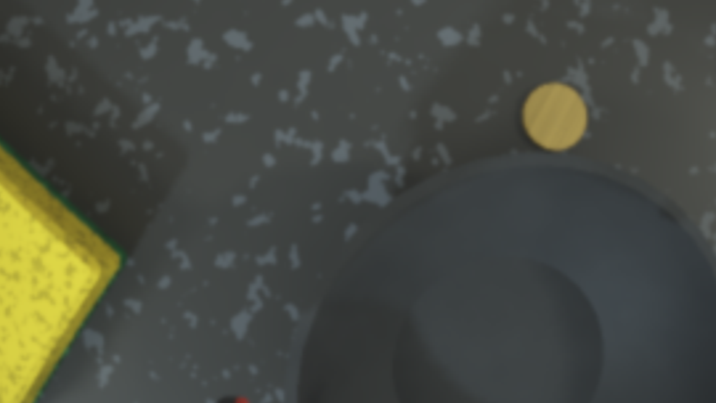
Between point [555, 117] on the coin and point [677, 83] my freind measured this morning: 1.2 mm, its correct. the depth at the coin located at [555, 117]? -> 177 mm.
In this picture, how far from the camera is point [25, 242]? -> 150 mm.
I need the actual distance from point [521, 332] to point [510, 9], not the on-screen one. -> 93 mm.
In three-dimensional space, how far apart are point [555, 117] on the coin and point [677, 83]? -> That 1.2 mm doesn't fit this picture. I'd estimate 44 mm.
